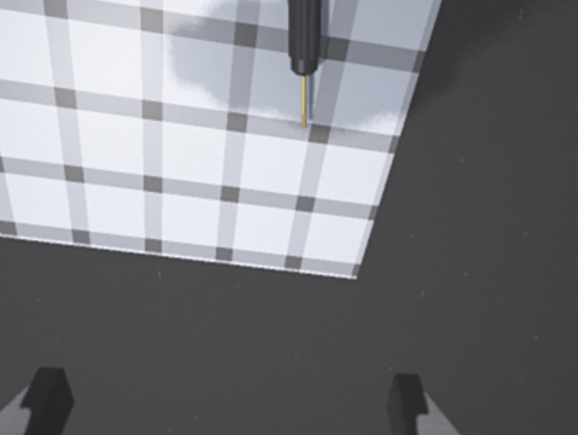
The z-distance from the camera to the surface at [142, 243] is 36 cm.
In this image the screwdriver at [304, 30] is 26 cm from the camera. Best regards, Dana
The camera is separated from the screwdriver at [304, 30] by 26 cm.
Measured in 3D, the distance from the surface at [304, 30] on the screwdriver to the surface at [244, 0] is 4 cm.
